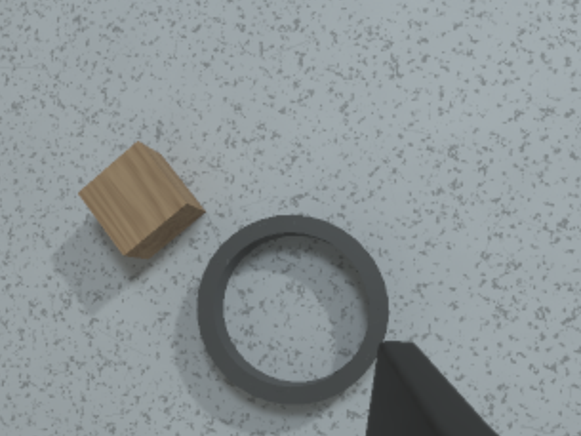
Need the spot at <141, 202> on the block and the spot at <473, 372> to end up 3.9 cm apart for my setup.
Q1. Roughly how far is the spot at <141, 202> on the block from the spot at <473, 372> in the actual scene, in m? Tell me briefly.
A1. roughly 0.182 meters

